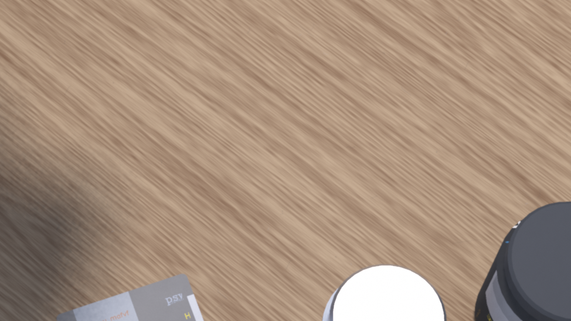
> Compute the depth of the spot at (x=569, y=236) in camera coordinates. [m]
Maybe 0.965m.
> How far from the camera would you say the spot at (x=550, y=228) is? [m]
Looks like 0.967m.
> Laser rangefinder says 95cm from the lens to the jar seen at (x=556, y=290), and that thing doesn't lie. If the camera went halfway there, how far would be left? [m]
Going by the figure you gave, it's 0.475m.
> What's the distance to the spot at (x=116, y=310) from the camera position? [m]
The camera is 1.041m from the spot at (x=116, y=310).
